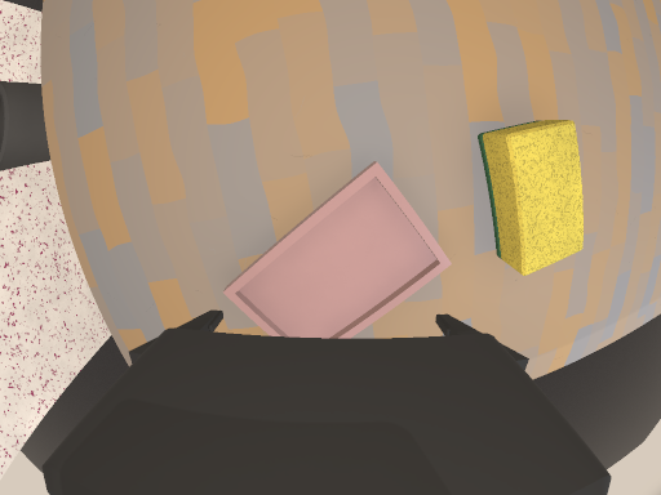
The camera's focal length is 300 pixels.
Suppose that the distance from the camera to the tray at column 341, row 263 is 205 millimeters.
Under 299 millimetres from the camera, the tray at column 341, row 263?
Yes
